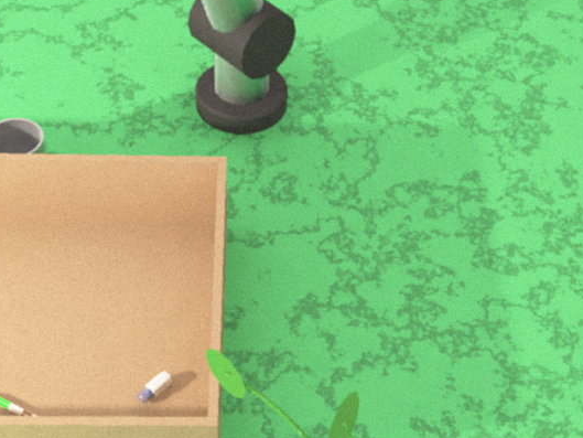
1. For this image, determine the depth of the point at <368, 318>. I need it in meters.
1.55 m
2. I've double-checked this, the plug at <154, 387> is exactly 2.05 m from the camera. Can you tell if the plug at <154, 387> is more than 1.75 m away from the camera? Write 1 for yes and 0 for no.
1
